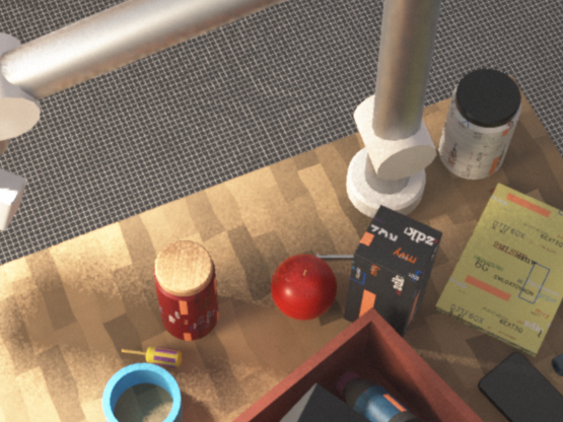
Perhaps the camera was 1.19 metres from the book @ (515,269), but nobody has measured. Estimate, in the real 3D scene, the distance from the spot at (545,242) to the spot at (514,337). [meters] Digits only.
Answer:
0.14
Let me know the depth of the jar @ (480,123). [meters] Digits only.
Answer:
1.53
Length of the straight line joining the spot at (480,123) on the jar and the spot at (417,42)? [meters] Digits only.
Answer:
0.26
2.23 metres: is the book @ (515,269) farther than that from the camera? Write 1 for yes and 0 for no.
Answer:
0
